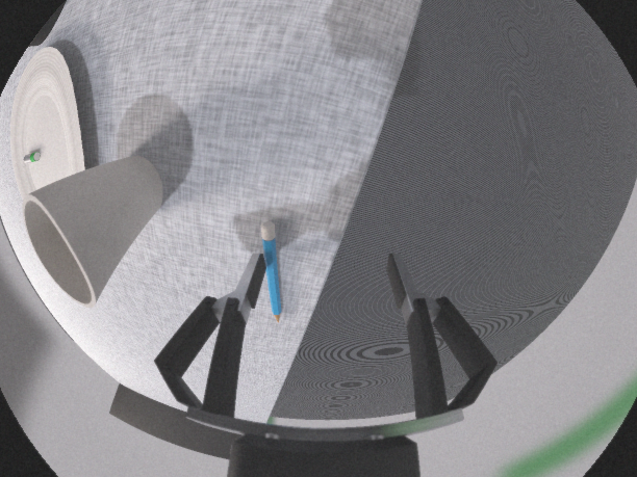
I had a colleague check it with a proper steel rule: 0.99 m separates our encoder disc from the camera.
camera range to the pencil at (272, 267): 0.15 m
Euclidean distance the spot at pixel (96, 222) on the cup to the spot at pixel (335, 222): 0.14 m
